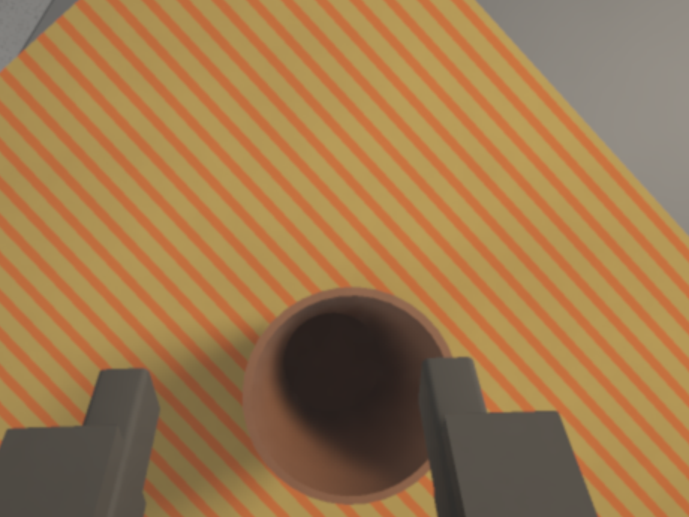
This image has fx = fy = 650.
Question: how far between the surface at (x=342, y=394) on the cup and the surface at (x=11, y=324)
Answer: 16.2 cm

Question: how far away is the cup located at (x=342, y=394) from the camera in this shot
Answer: 31.4 cm

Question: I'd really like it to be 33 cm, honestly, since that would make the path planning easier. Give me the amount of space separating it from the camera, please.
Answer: 31.4 cm

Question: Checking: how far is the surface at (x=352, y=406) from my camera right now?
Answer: 31.3 cm

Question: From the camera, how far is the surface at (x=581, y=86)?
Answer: 33.3 cm

